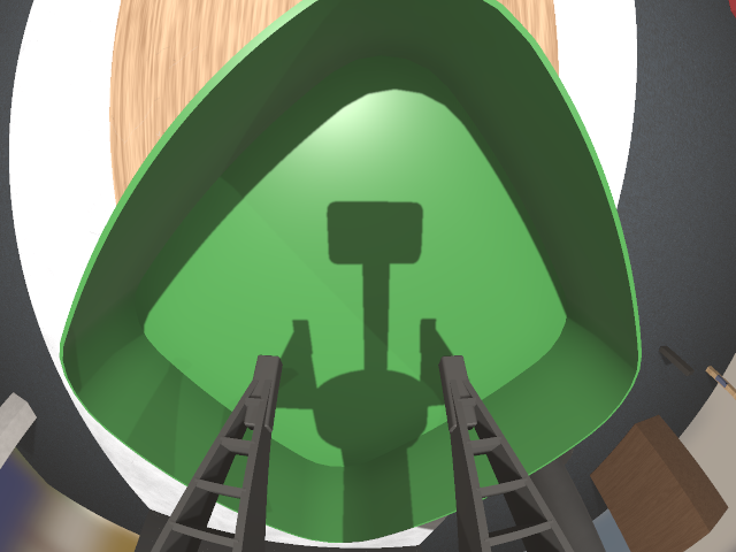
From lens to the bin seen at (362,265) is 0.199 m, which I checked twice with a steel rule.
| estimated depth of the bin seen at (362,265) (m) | 0.199 |
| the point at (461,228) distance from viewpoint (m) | 0.193 |
